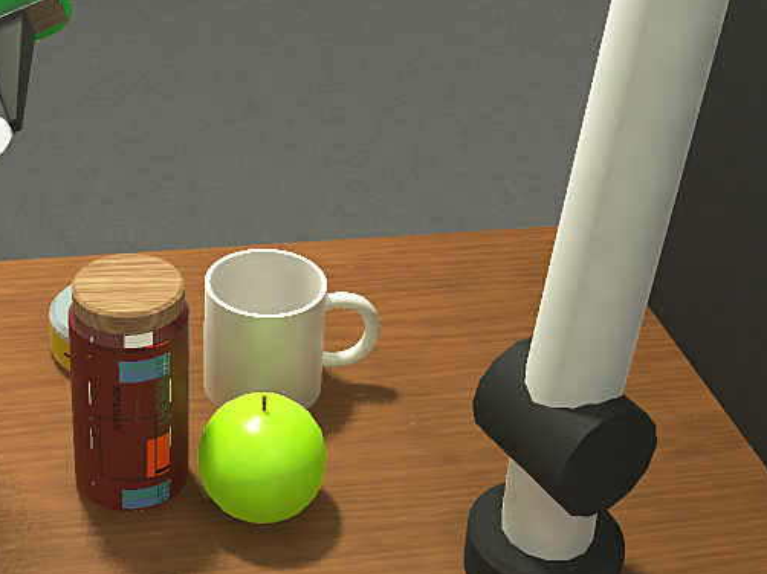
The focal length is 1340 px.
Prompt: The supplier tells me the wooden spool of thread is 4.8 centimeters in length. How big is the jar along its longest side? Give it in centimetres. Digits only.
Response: 14.9

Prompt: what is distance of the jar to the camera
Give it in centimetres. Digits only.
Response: 73.4

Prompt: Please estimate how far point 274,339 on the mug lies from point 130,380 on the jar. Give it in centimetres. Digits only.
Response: 12.6

